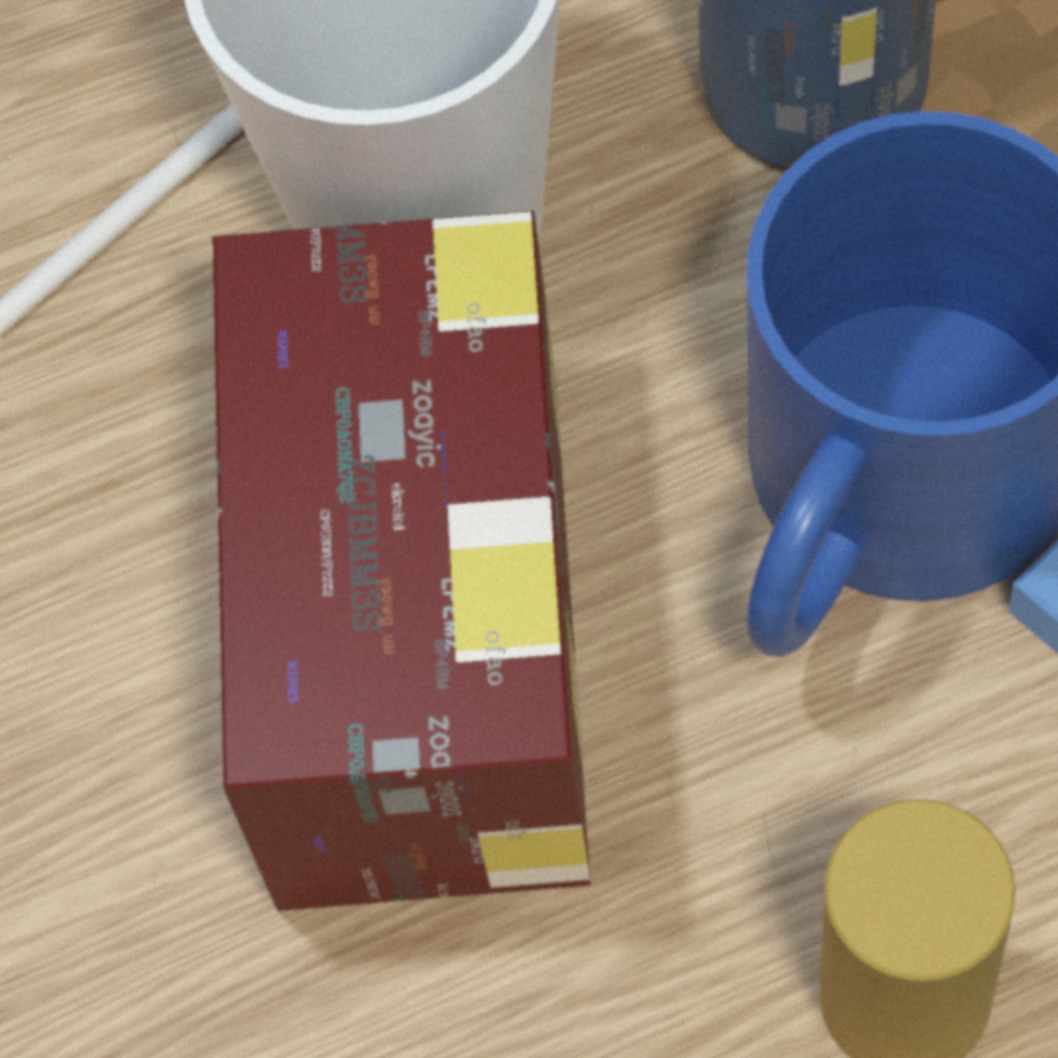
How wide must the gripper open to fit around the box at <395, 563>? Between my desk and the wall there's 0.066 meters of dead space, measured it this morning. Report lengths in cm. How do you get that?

Depth: about 62.1 cm
Endpoints: (219, 573), (568, 549)
Size in the image = sqrt((568 - 219)^2 + (573 - 549)^2) = 350 px
Focal length: about 3210 px
Actual size = depth * size in the image / focal length = 62.1 * 350 / 3210 = 6.8 cm
